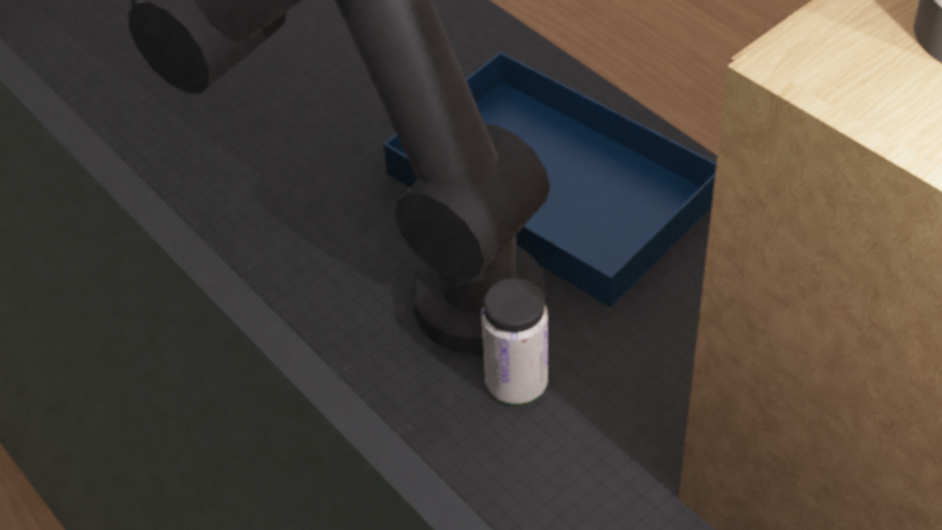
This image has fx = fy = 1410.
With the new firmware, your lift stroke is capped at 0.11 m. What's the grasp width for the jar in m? 0.06 m
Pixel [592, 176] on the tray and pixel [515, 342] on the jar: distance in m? 0.34 m
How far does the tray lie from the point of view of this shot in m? 1.57 m
